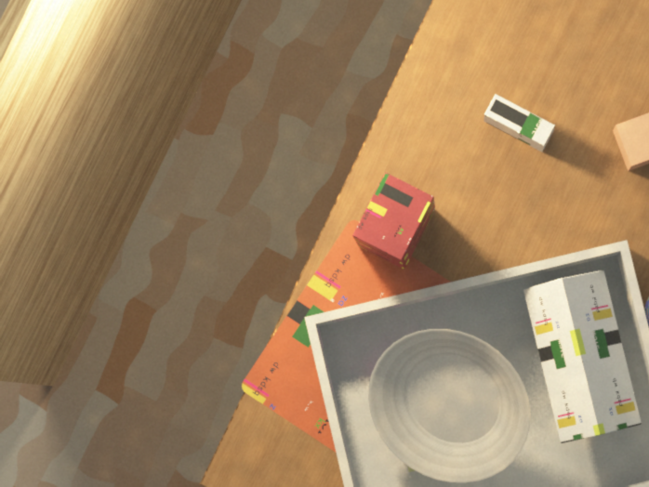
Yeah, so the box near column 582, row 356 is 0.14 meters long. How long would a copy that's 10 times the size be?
1.4 meters
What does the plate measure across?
0.15 meters
